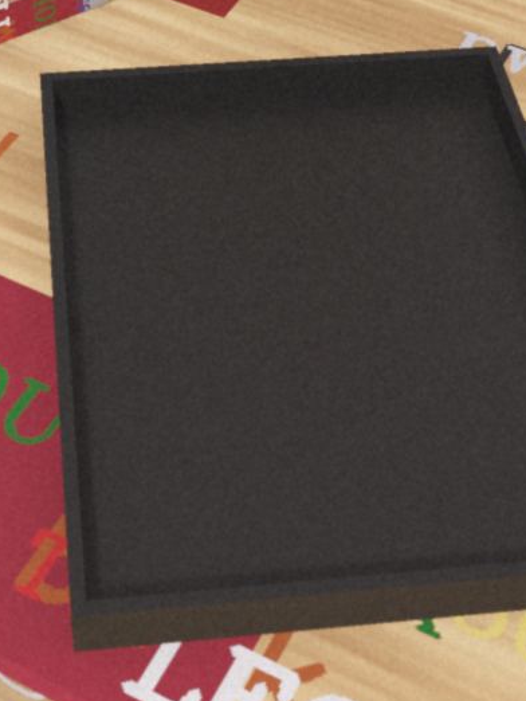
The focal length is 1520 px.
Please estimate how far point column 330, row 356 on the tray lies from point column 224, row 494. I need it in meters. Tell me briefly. That's roughly 0.04 m.
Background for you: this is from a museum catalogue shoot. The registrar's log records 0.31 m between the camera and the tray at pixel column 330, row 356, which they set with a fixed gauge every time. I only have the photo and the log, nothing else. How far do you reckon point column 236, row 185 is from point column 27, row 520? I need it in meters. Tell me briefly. 0.1 m
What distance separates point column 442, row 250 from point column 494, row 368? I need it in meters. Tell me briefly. It comes to 0.03 m.
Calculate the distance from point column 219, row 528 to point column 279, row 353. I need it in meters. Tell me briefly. Straight line: 0.04 m.
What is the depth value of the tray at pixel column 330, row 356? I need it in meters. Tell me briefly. 0.31 m, as you mentioned.
